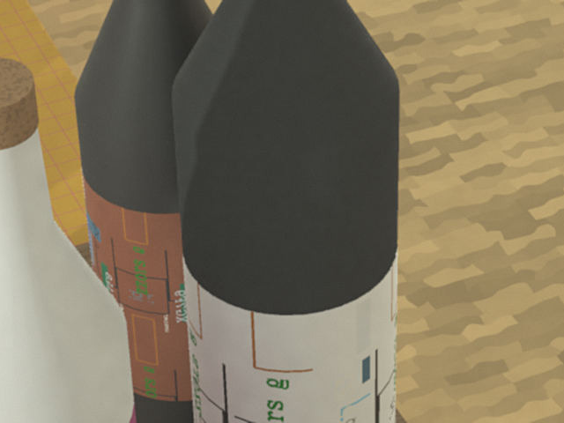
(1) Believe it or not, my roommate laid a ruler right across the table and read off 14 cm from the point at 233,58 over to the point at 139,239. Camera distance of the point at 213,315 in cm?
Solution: ~81.6 cm.
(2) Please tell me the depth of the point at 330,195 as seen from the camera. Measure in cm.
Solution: ~76.7 cm.
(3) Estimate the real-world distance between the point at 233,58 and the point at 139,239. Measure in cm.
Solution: 14 cm.
